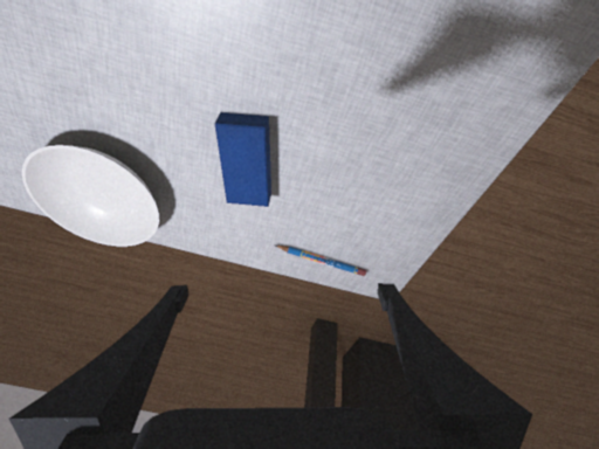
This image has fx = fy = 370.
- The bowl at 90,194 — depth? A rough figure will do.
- ~46 cm.
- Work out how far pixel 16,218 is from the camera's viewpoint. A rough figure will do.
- ~196 cm.
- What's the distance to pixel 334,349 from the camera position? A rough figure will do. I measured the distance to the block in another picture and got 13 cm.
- ~224 cm.
